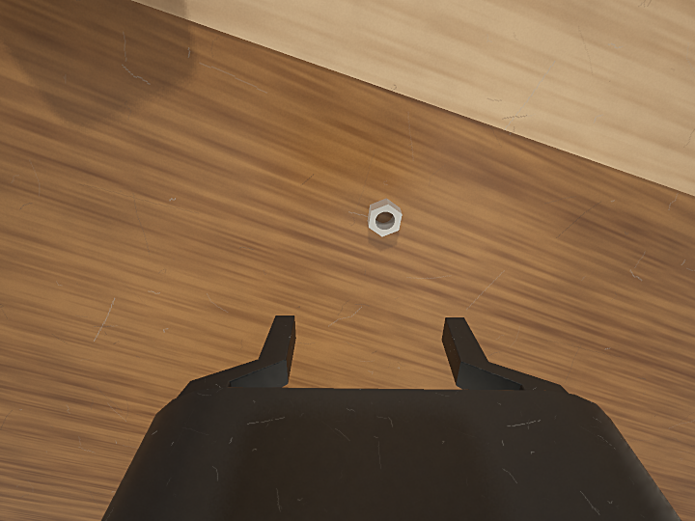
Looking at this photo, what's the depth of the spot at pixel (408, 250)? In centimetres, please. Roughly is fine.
Approximately 22 cm
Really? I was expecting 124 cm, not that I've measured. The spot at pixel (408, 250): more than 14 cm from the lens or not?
Yes
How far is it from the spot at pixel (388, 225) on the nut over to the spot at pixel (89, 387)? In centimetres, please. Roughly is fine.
Approximately 23 cm
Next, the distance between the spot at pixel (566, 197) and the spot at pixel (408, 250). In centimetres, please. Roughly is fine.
Approximately 9 cm
